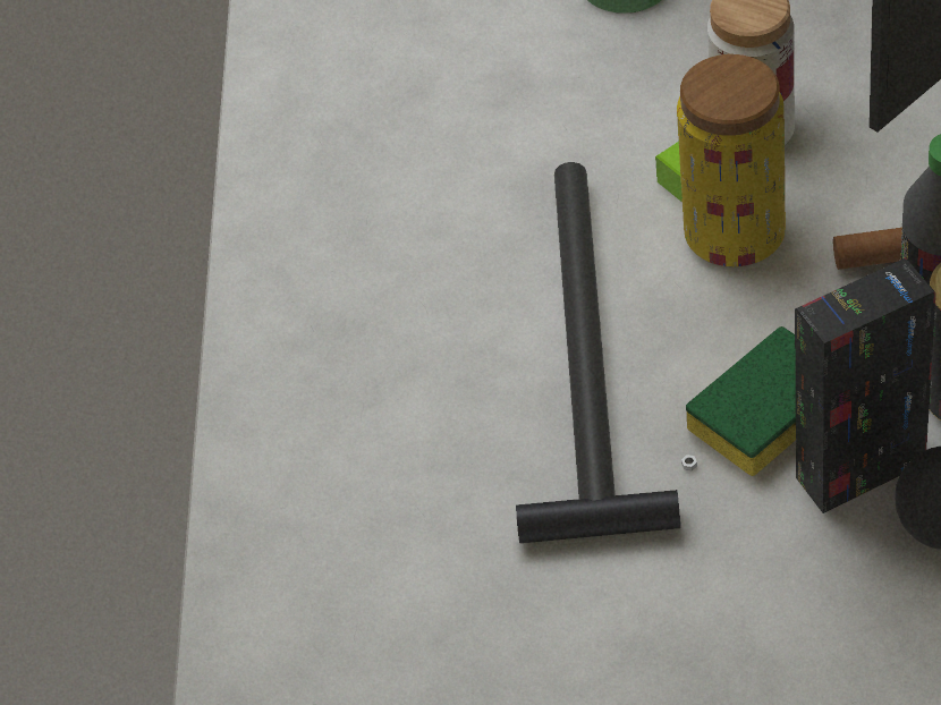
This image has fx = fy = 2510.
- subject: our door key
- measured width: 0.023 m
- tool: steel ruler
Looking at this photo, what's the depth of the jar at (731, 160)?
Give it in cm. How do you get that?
Real size ≈ 7.3 cm
Edges: (681, 161), (784, 159)
Size in the image = √((784 - 681)² + (161 - 159)²) = 103 px
Distance from the camera = focal length × real size / size in the image = 2510 × 7.3 / 103 = 177.9 cm
